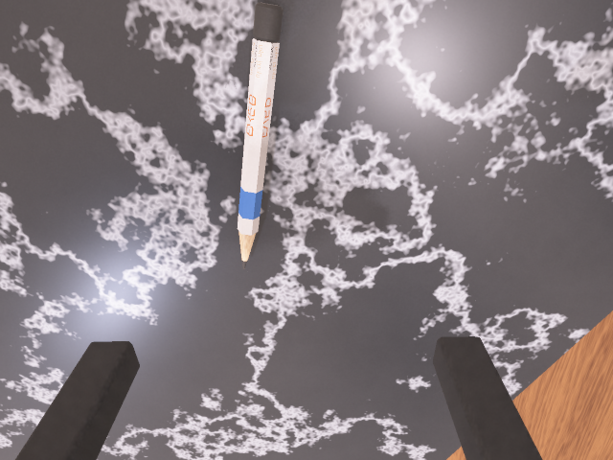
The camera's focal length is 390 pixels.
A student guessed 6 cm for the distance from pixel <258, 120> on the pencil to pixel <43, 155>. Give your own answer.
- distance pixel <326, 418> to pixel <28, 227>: 21 cm
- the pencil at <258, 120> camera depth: 15 cm
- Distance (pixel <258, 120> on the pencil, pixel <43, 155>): 10 cm
